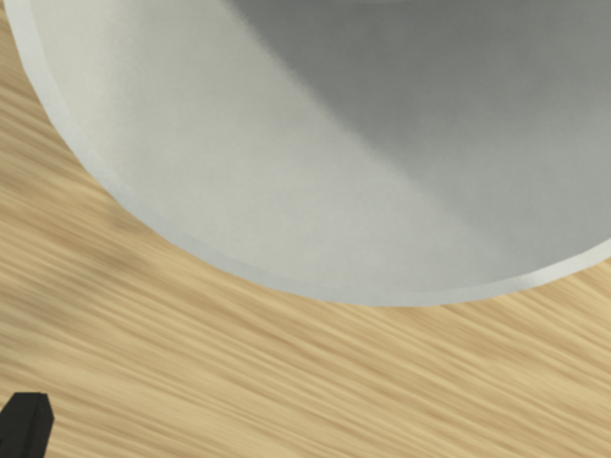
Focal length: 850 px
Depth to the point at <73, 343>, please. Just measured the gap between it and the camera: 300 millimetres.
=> 300 millimetres
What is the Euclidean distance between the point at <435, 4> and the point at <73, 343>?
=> around 178 millimetres
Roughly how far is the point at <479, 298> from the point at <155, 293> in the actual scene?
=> around 168 millimetres
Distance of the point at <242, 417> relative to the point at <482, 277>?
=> around 211 millimetres
